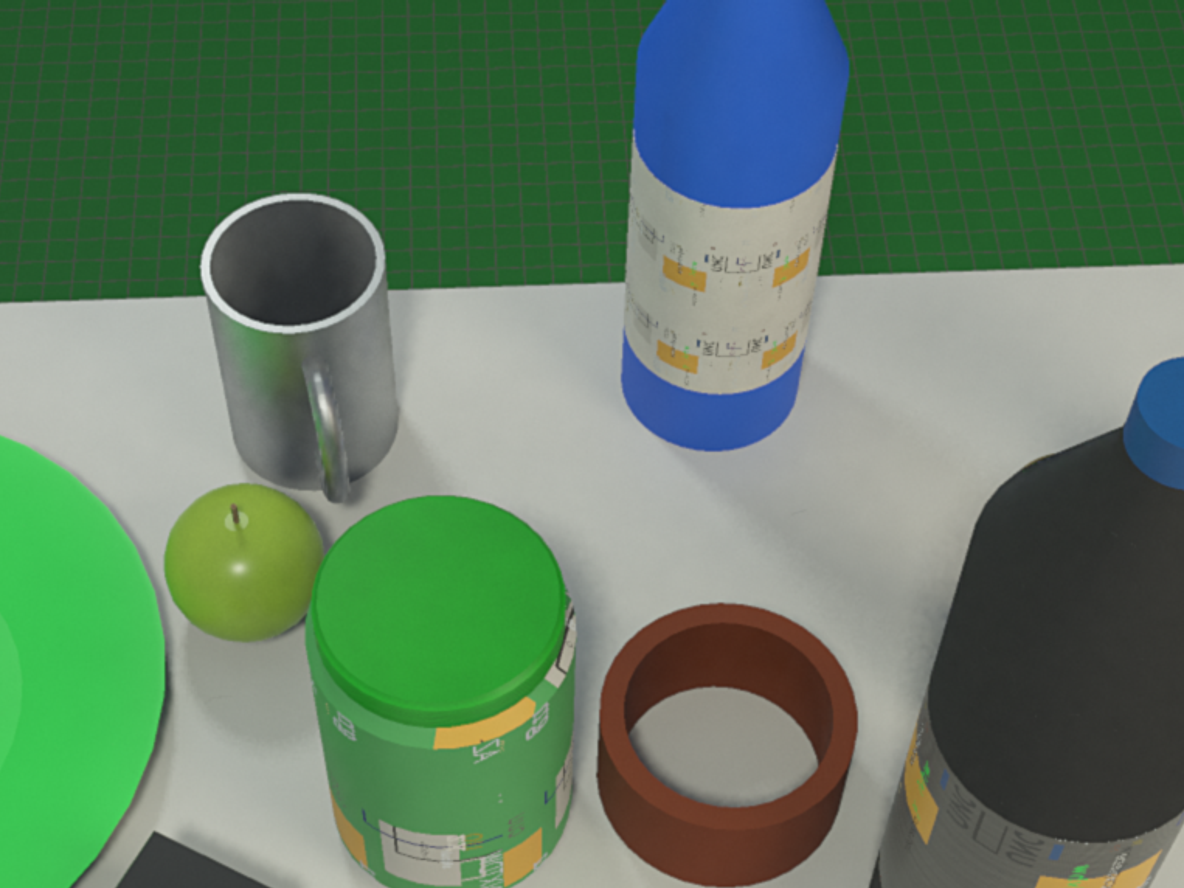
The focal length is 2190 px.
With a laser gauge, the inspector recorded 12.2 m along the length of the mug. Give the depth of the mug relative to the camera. That's 83.2 cm.
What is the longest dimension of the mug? That 12.2 m doesn't fit this picture. I'd estimate 12.2 cm.
